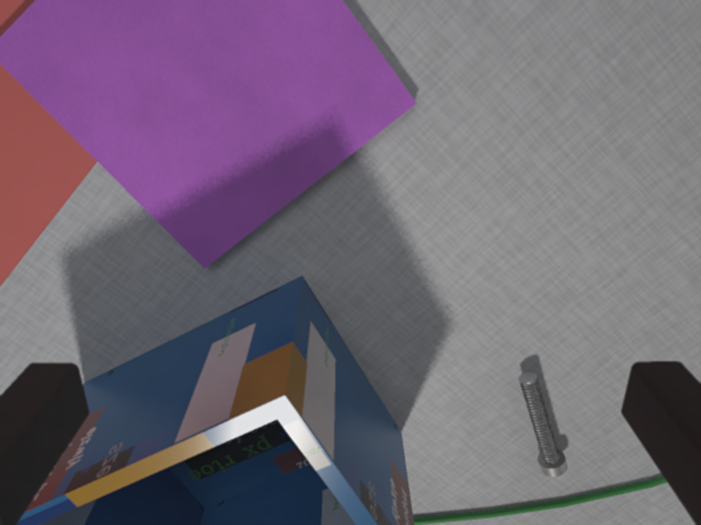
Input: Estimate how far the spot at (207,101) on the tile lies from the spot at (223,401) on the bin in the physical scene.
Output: 101 mm
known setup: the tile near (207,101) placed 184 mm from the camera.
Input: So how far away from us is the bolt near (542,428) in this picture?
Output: 237 mm
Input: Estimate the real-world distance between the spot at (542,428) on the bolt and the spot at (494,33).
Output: 157 mm
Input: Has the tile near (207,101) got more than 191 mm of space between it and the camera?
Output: no
